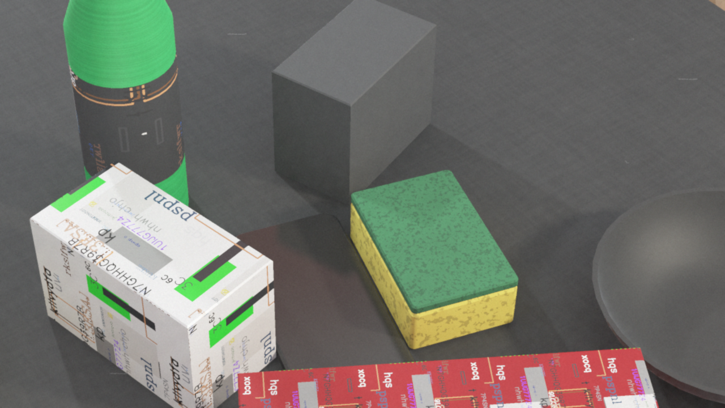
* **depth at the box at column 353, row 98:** 857 millimetres
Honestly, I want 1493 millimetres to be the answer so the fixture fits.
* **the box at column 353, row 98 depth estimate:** 857 millimetres
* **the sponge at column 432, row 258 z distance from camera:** 825 millimetres
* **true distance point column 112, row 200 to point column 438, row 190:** 193 millimetres
